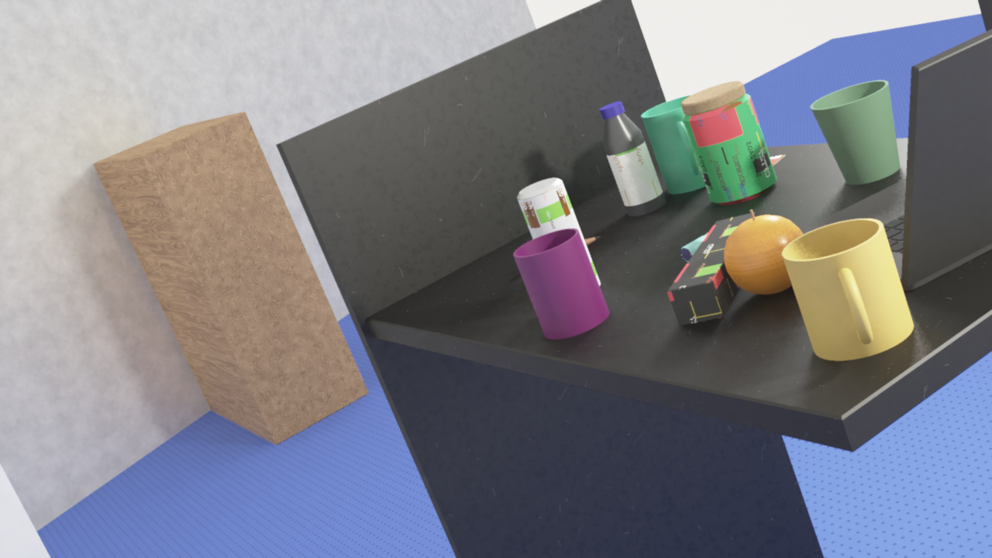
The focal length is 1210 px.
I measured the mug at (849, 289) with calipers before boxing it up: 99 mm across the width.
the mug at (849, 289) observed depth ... 1132 mm.
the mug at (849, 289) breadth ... 99 mm.
